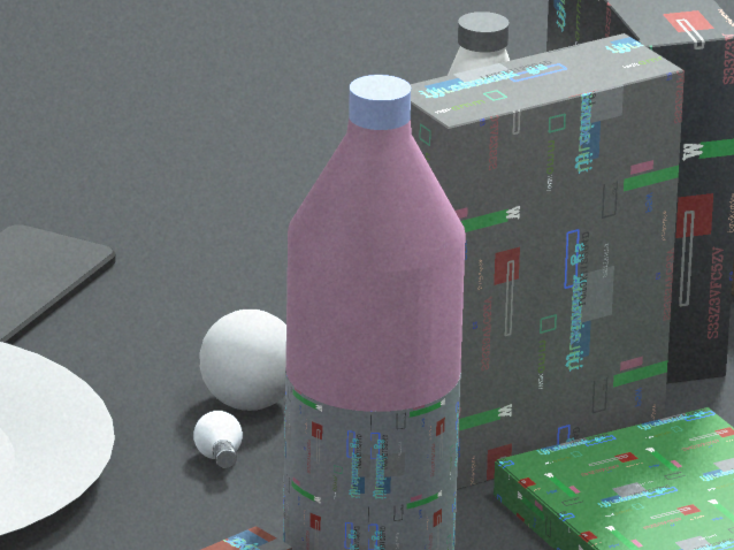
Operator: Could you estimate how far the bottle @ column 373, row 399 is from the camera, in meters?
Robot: ~2.32 meters
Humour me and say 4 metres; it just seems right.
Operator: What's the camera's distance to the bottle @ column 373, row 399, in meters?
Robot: ~2.32 meters
